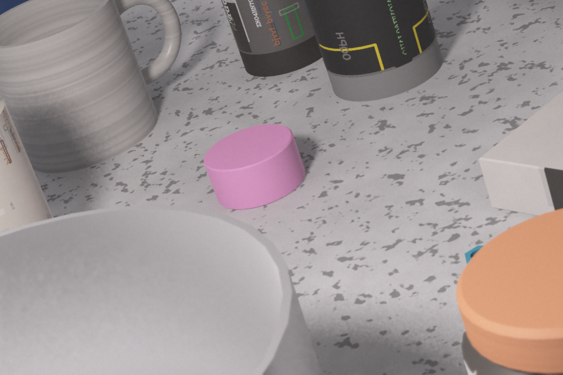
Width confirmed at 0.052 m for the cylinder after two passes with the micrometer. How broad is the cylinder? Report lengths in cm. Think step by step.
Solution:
Actual span ≈ 5.2 cm (your figure)
No estimate is needed, so the answer is 5.2 cm.
